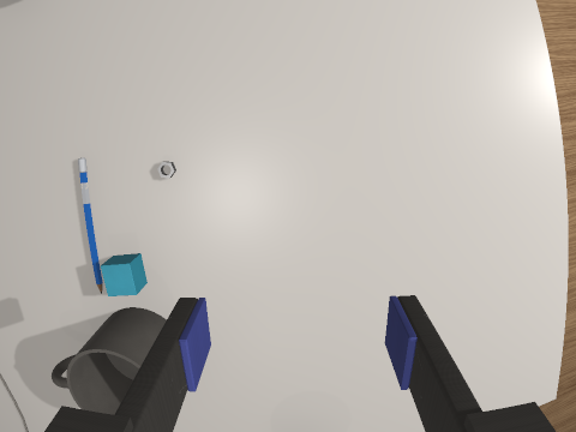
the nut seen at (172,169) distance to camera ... 0.311 m.
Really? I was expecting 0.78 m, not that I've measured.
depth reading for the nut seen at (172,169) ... 0.311 m.
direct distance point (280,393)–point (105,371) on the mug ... 0.175 m.
